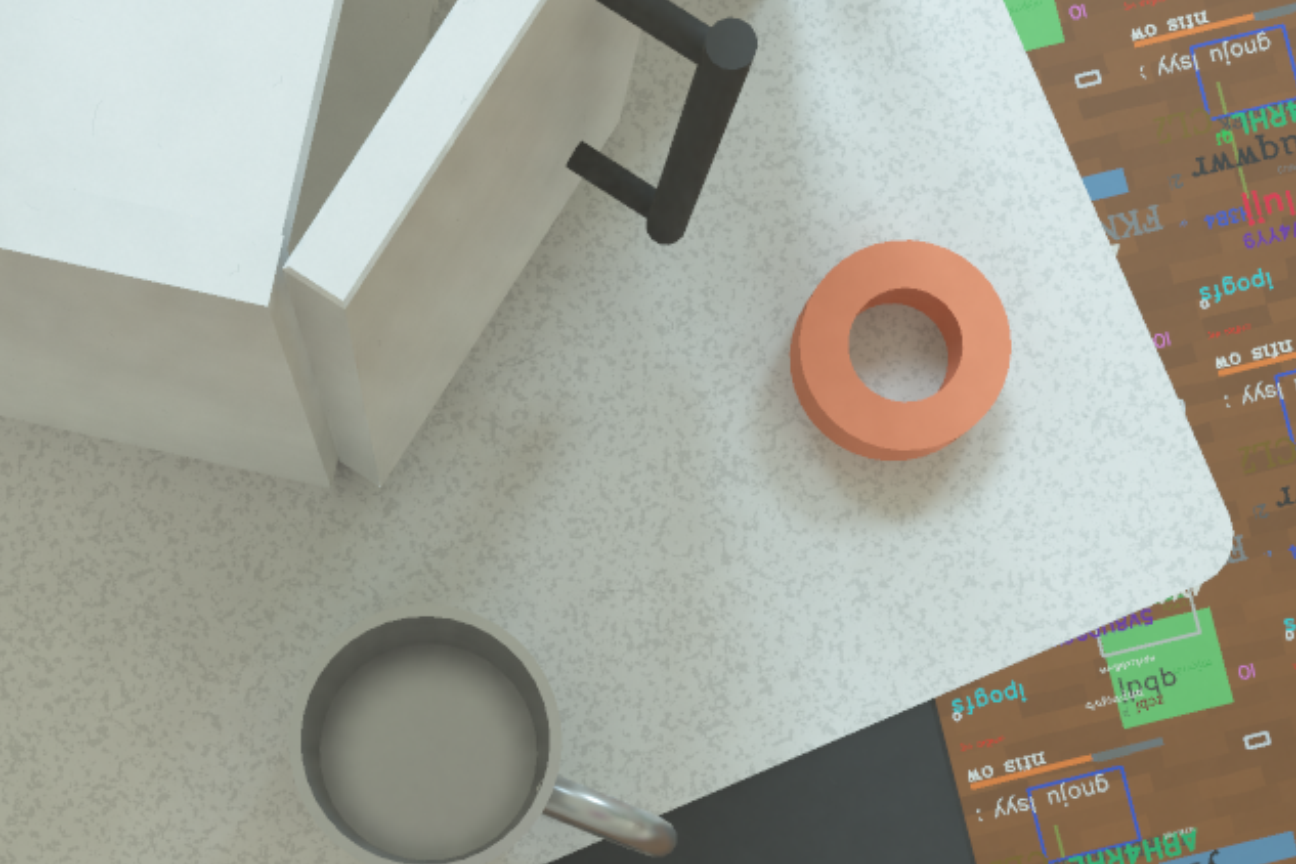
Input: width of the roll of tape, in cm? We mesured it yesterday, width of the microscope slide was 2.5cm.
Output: approx. 6cm
